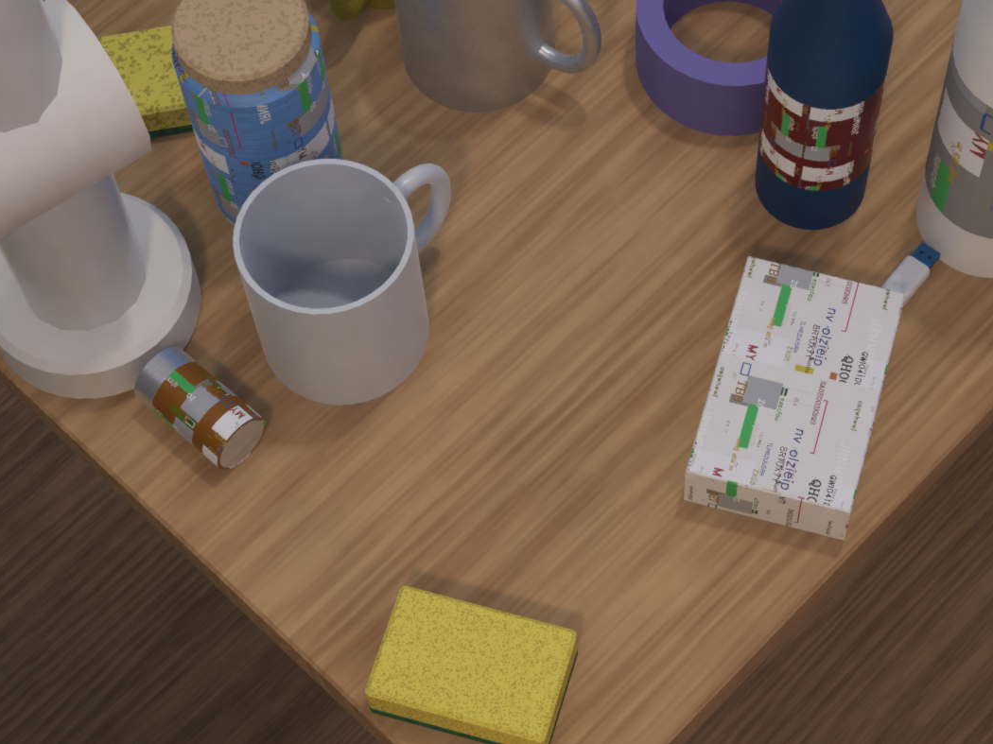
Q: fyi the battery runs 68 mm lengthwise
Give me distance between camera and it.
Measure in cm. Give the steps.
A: Real size: about 6.8 cm (as stated)
Endpoints: (147, 363), (250, 451)
Size in pixels = sqrt((250 - 147)^2 + (451 - 363)^2) = 135 px
Focal length: about 2240 px
Depth = focal length * real size / size in pixels = 2240 * 6.8 / 135 = 112.8 cm
